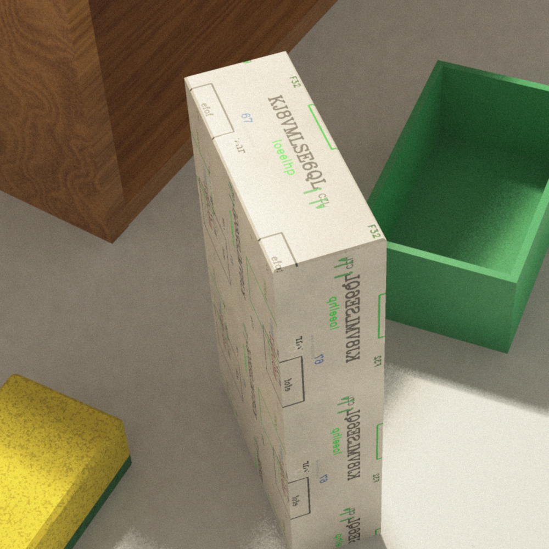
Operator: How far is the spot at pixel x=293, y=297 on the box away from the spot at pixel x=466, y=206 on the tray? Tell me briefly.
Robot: It's about 0.26 metres.
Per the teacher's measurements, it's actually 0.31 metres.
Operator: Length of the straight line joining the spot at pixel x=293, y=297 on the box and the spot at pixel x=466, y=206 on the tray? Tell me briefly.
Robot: From what you told me, 0.31 metres.
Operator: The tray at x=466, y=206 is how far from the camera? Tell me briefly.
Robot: 0.84 metres from the camera.
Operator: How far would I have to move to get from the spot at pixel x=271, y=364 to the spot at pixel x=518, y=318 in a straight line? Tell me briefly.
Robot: 0.22 metres
